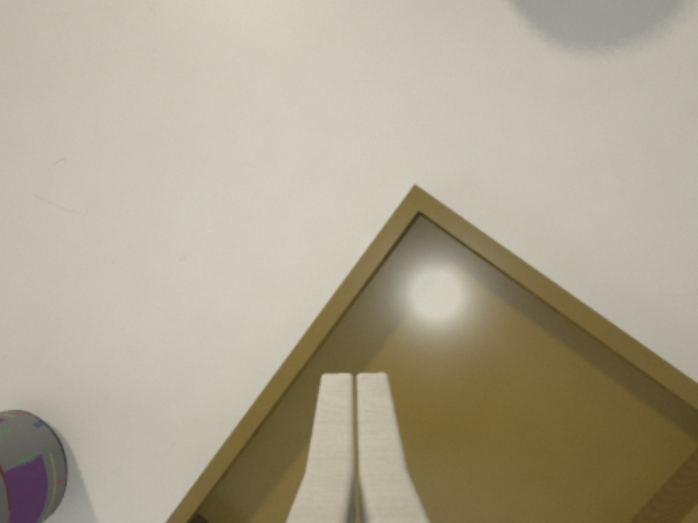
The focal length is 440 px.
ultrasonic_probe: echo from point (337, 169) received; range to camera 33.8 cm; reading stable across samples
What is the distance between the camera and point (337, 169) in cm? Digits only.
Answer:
33.8
